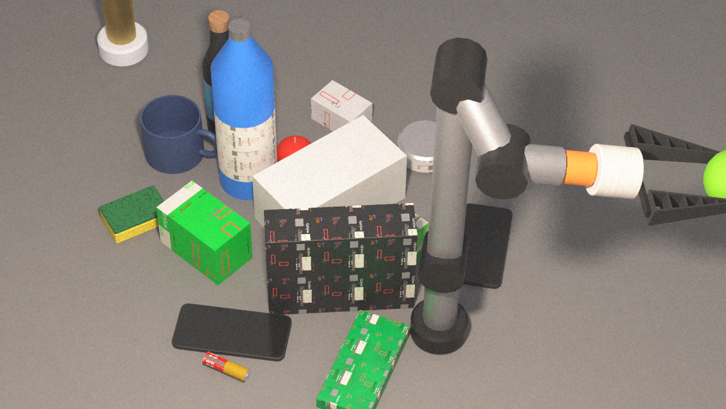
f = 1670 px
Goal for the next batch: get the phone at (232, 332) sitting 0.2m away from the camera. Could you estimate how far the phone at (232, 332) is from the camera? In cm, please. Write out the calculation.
True span ≈ 15.9 cm
Endpoints: (176, 325), (288, 339)
Span in the image = √((288 - 176)² + (339 - 325)²) = 113 px
Depth = focal length × true span / span in the image = 1670 × 15.9 / 113 = 235.0 cm
